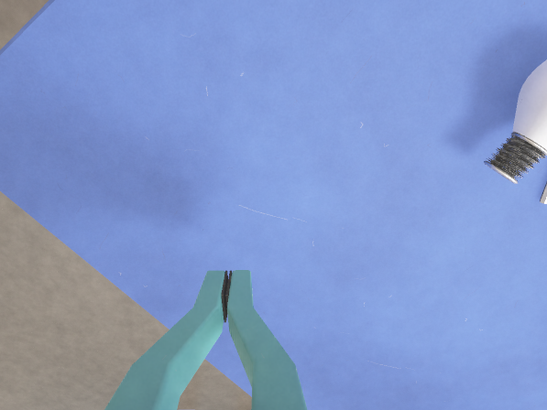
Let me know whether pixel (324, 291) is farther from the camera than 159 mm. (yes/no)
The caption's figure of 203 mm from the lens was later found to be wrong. yes
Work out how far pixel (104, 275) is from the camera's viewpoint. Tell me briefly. Pixel (104, 275) is at a depth of 197 mm.
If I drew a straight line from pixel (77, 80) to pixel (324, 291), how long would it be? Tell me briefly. Measured point to point, pixel (77, 80) and pixel (324, 291) are 177 mm apart.
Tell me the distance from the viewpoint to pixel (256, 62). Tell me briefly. The depth of pixel (256, 62) is 141 mm.
